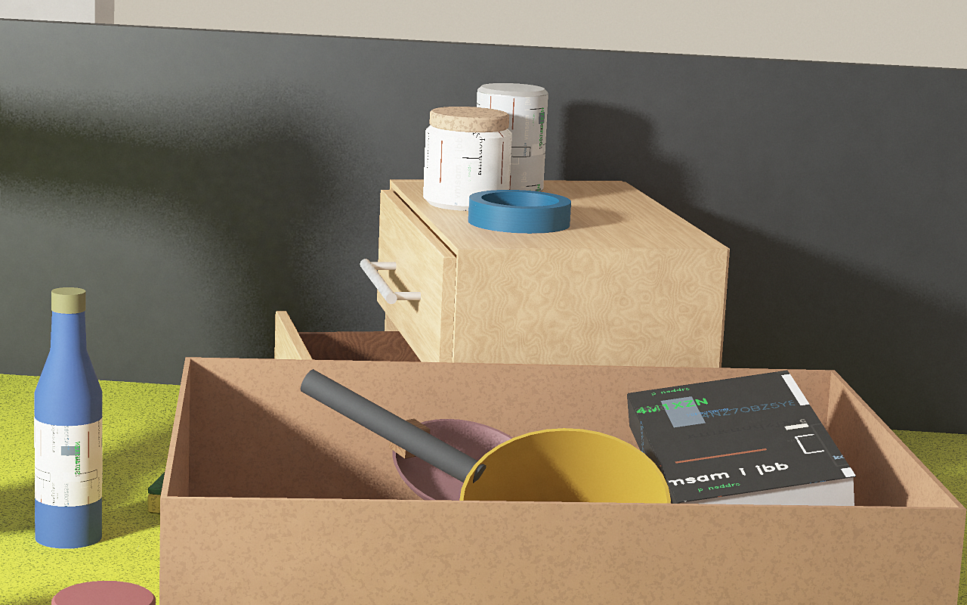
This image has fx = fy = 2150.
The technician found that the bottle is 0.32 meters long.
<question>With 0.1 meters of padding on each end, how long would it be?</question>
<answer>0.52 meters</answer>
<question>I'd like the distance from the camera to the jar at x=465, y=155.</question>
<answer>Approx. 2.88 meters</answer>
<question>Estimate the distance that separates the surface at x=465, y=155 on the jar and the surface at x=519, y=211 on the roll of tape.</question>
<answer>Approx. 0.16 meters</answer>
